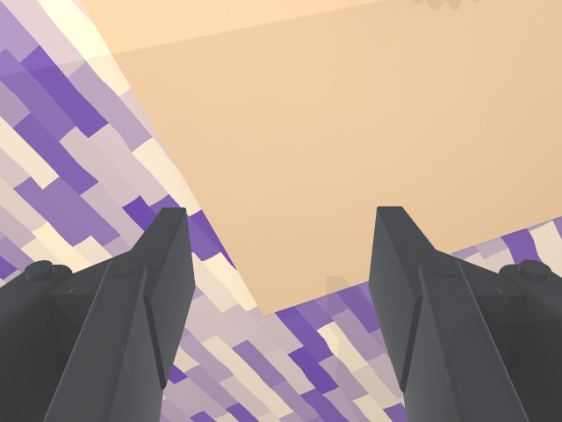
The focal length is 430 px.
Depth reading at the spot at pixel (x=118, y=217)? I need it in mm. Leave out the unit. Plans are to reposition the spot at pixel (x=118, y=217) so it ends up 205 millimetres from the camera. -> 163
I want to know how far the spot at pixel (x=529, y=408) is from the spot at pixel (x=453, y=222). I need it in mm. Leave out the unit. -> 97
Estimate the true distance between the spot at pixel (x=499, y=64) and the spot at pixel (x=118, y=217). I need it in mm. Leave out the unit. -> 143
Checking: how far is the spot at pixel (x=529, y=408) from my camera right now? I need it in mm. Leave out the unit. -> 75
